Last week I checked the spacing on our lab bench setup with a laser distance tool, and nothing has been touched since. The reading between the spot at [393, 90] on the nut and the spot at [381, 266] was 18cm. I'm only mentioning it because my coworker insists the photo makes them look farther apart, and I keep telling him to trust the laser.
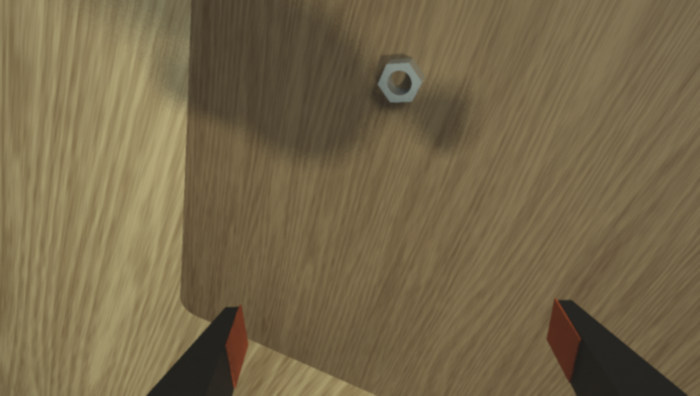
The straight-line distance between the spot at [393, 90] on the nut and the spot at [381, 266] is 18cm.
